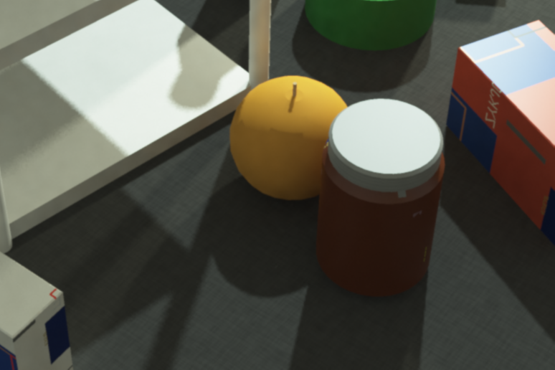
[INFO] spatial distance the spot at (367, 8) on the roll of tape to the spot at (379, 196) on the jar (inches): 9.6
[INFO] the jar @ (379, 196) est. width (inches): 2.8
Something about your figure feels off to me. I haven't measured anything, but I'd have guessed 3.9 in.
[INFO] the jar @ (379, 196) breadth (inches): 2.8
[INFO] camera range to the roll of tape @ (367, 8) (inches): 38
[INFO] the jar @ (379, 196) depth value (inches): 29.7
